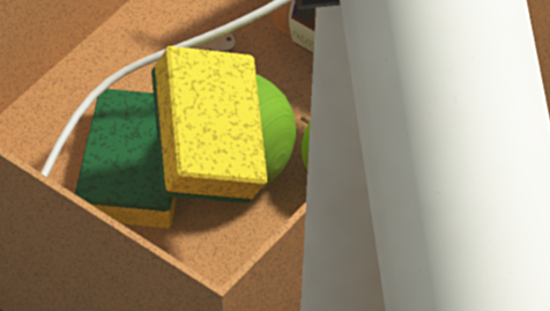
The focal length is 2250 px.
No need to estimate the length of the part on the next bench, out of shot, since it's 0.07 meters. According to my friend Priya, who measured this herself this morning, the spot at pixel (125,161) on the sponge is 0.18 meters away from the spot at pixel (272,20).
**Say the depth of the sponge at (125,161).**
1.49 meters

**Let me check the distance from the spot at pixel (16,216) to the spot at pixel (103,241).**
0.08 meters

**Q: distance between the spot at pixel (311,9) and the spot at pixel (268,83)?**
0.08 meters

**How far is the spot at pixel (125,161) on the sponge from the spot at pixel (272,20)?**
0.18 meters

